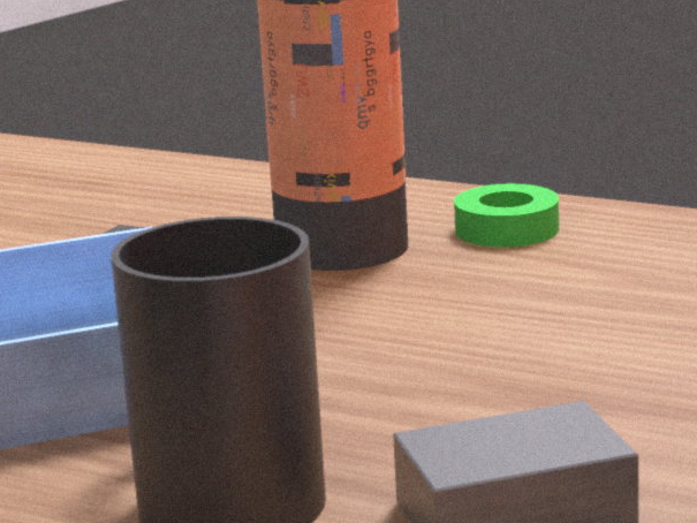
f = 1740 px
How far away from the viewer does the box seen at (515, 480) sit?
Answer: 645 millimetres
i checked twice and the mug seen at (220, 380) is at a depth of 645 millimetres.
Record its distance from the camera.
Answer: 645 millimetres
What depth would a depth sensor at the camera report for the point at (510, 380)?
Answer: 805 millimetres
